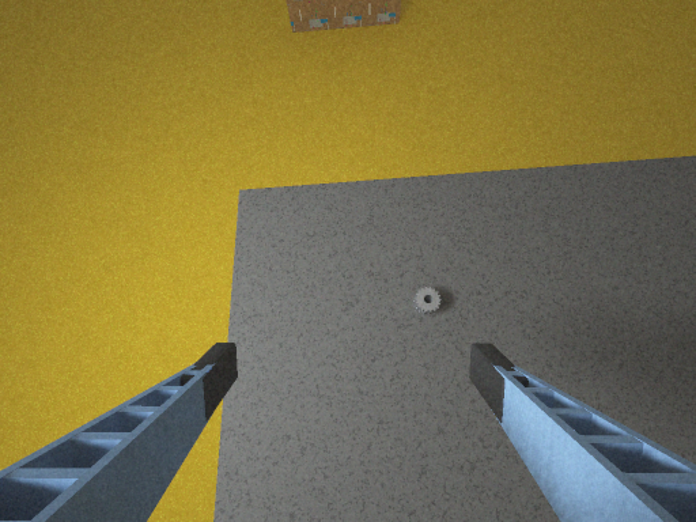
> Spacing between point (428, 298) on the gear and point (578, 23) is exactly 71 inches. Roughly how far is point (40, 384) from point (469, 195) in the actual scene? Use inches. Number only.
51.2
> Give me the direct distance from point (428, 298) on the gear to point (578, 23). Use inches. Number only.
71
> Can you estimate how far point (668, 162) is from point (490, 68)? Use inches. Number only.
48.2
